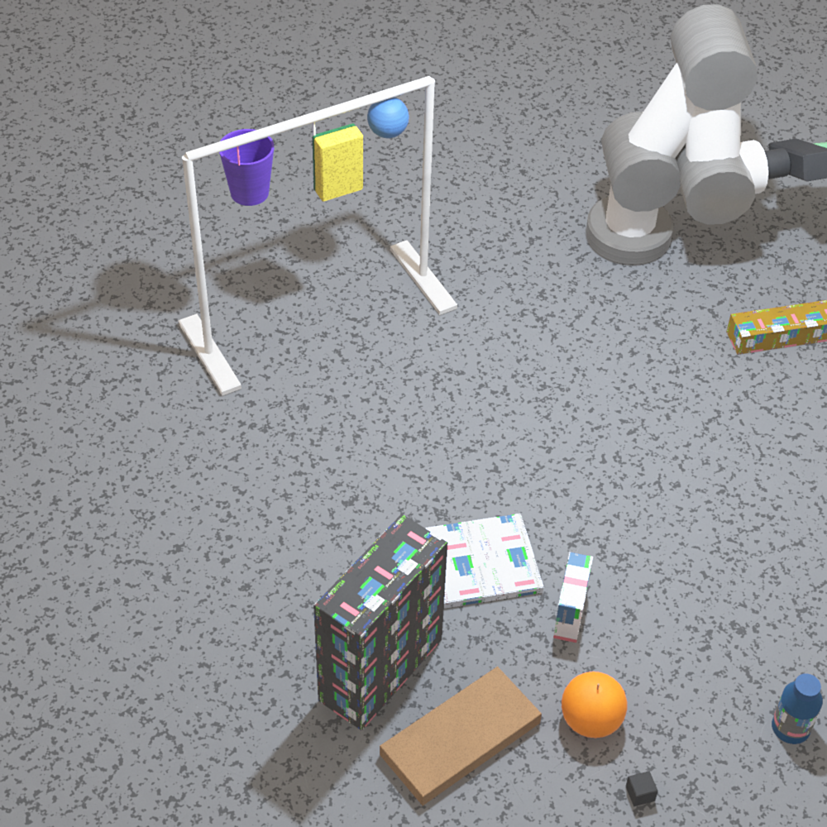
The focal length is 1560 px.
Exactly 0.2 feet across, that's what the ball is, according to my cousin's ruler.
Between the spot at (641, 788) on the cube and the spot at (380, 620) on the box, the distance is 1.3 feet.
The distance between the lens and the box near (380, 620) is 6.3 feet.
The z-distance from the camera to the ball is 7.5 feet.
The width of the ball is 0.2 feet.
